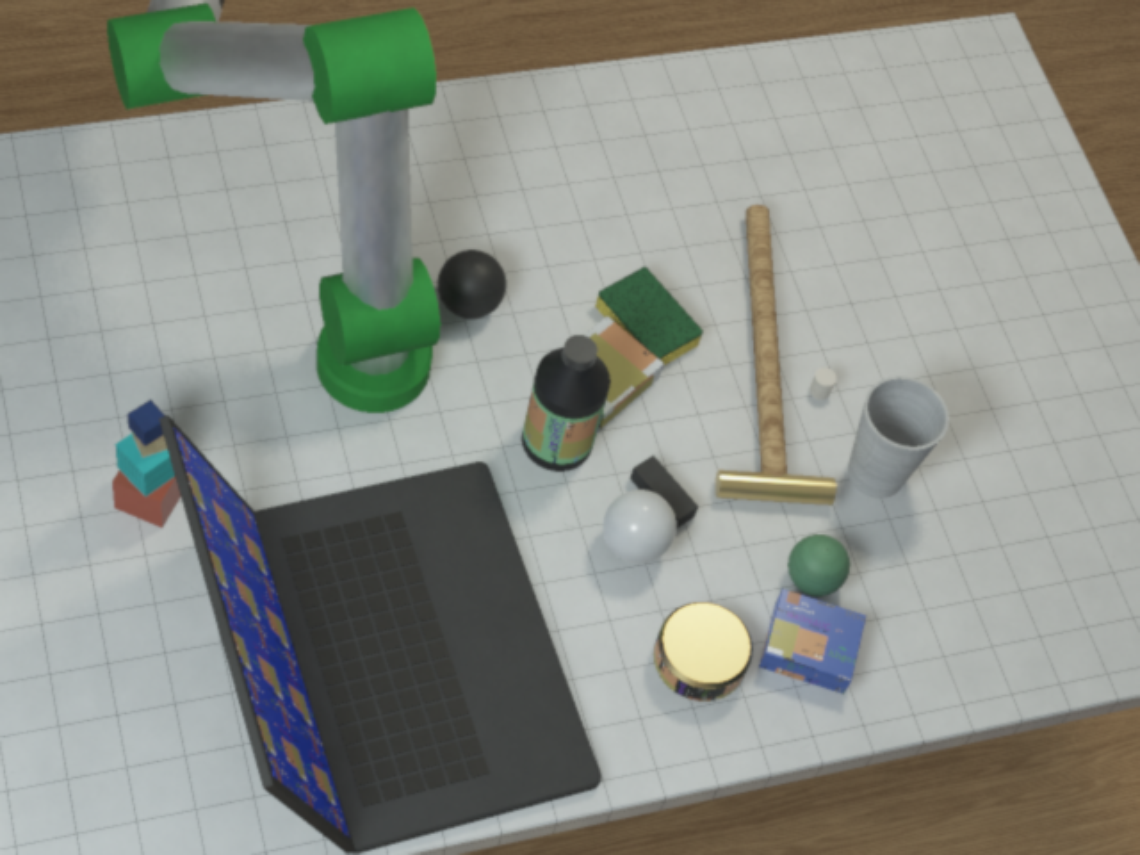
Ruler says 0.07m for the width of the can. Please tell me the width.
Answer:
0.07m.
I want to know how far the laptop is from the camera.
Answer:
1.53m.
